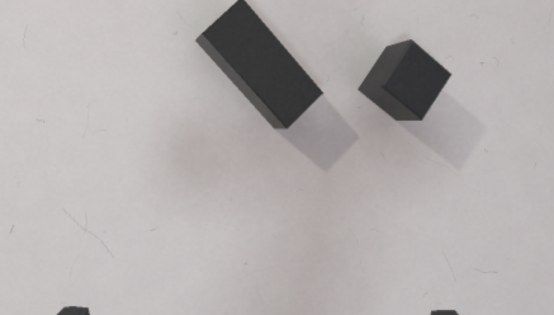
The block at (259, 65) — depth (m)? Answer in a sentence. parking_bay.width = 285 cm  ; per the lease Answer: The distance between the lens and the block at (259, 65) is 0.33 m.
